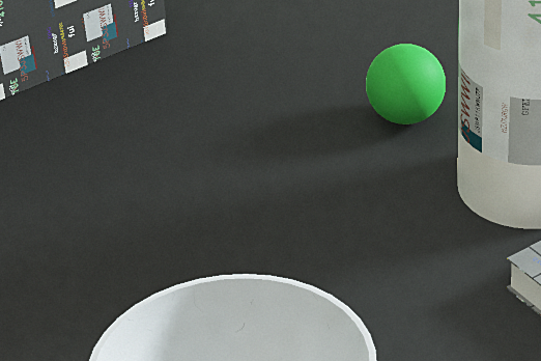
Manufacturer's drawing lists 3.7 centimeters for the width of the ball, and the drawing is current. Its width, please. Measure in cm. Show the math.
Real size = 3.7 cm, as given
There's nothing to calculate: the width is 3.7 cm.
